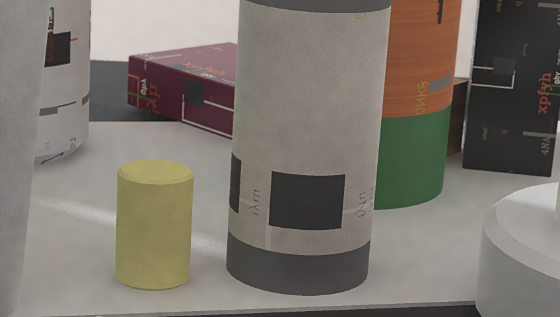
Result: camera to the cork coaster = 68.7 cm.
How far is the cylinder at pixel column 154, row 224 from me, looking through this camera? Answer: 43.5 cm.
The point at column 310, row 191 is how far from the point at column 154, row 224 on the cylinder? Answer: 5.4 cm.
